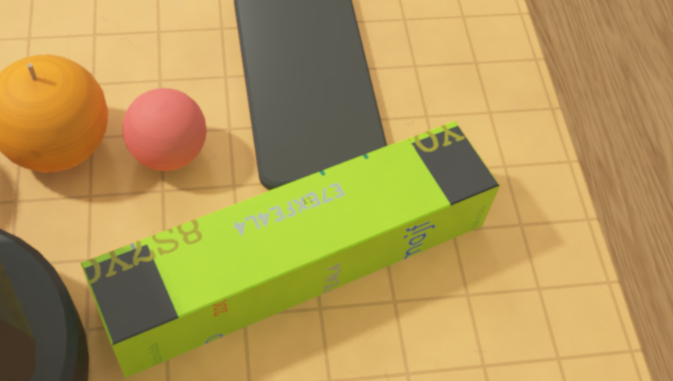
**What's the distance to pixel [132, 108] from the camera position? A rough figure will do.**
17 inches

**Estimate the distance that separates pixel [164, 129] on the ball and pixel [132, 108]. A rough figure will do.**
1 inch

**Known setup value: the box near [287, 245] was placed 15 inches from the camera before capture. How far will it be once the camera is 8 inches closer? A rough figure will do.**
7 inches

